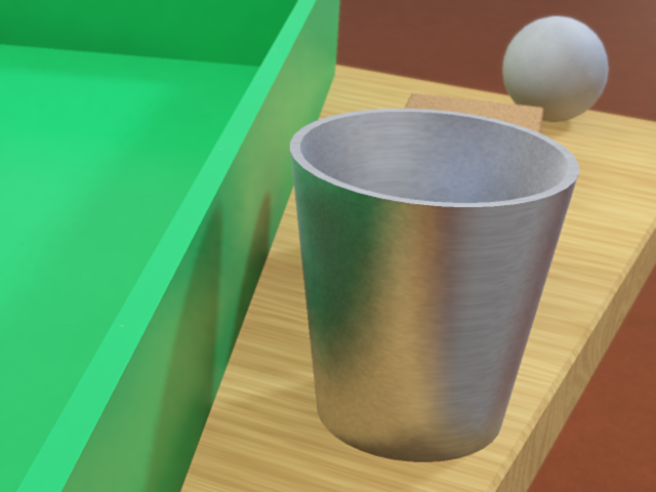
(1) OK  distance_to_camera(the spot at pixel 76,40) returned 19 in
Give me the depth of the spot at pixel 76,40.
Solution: 19 in.
